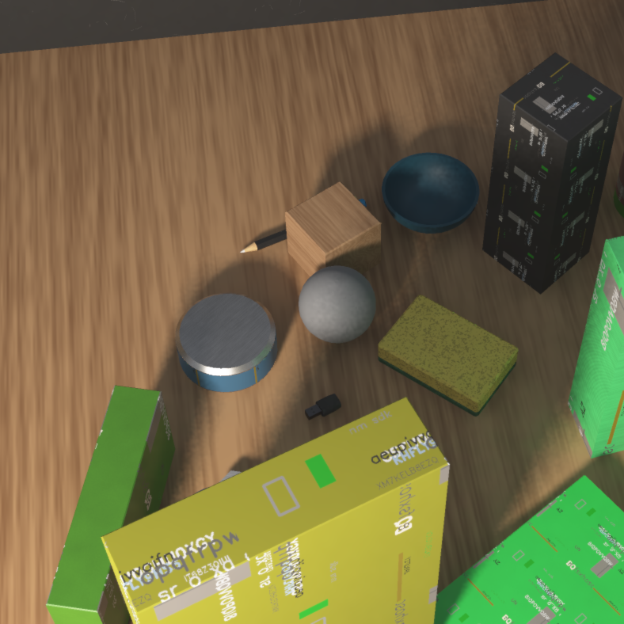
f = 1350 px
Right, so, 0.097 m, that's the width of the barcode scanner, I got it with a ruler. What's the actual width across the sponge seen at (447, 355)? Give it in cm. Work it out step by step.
Distance from the camera ≈ 115.1 cm
Opposite edges: (427, 388), (467, 319)
Apparent size = √((467 − 427)² + (388 − 319)²) = 80 px
Physical size = distance from the camera × apparent size ÷ focal length = 115.1 × 80 ÷ 1350 = 6.8 cm
